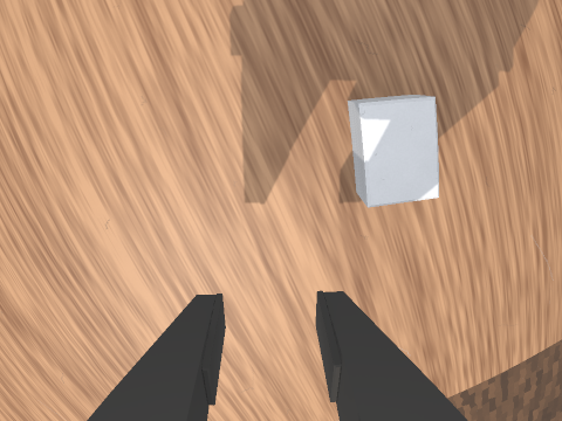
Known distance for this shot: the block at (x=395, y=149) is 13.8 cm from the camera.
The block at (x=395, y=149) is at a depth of 13.8 cm.
